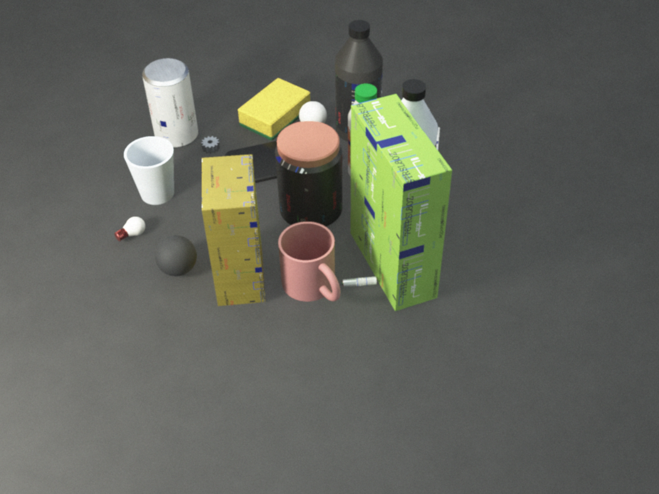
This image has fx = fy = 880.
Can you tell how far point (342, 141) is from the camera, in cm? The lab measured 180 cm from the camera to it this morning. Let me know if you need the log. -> 180 cm
